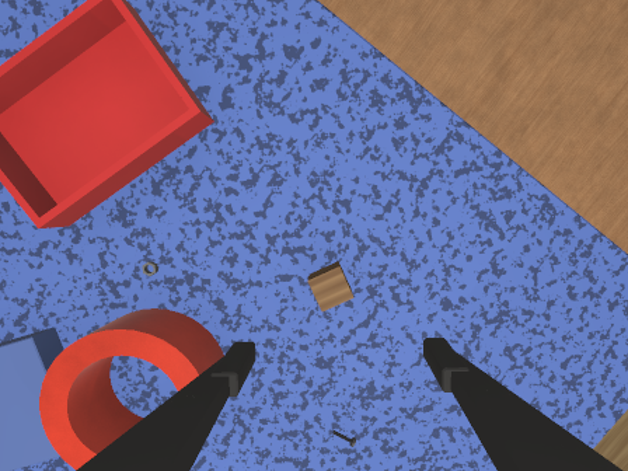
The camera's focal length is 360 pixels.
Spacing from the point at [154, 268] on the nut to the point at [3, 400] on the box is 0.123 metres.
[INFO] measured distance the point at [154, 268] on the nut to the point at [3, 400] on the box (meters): 0.123
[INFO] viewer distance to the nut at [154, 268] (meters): 0.243
